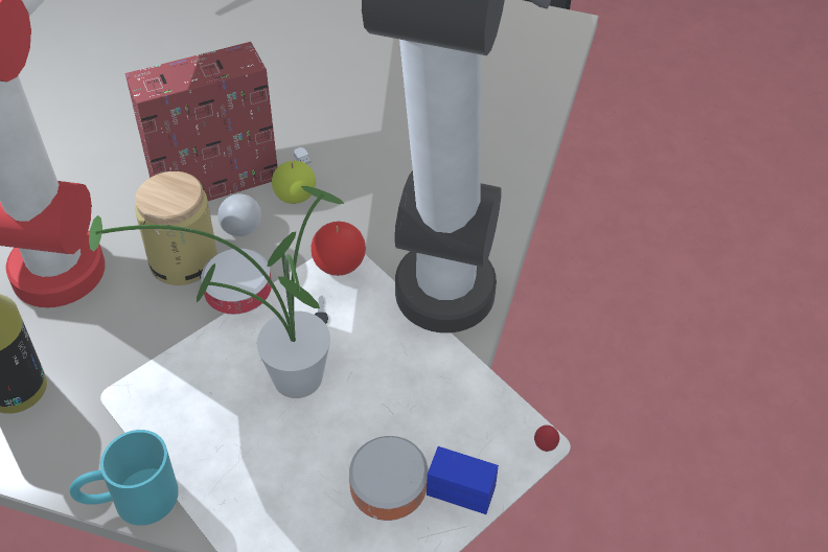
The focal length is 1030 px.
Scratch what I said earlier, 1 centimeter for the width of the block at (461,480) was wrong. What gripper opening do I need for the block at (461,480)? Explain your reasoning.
Distance ≈ 108.9 cm
Edges: (428, 469), (493, 490)
Apparent size = √((493 − 428)² + (490 − 469)²) = 68 px
Physical size = distance × apparent size / focal length = 108.9 × 68 / 1030 = 7.2 cm
